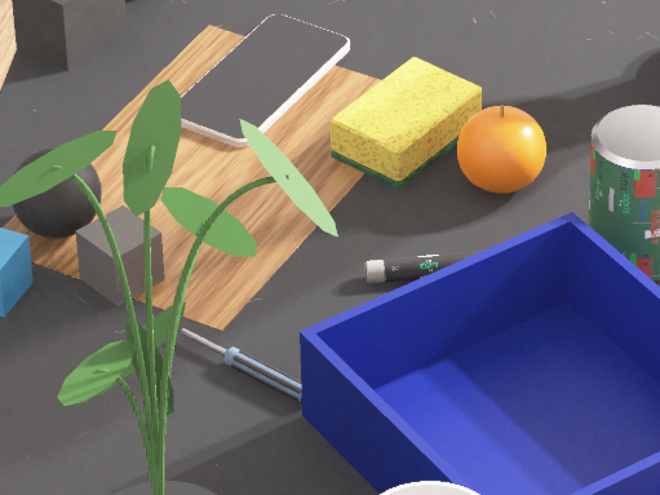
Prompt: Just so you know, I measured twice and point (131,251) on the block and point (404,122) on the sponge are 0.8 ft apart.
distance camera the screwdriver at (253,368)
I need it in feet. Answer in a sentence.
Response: The camera is 7.8 ft from the screwdriver at (253,368).

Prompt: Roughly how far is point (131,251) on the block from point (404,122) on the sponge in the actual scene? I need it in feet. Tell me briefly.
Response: 0.8 ft, going by the figure you gave.

